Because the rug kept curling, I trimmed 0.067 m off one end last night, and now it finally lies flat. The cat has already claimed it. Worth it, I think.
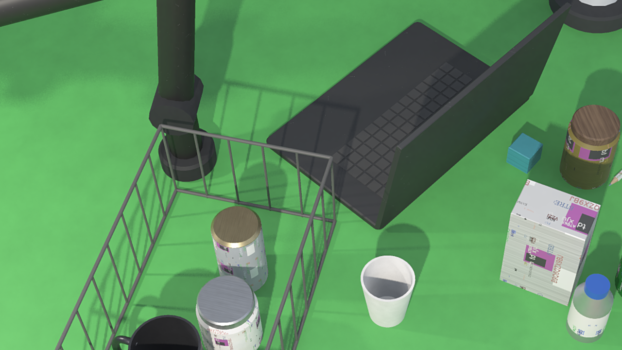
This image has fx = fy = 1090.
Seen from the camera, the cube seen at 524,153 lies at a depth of 1.6 m.
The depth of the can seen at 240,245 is 1.4 m.
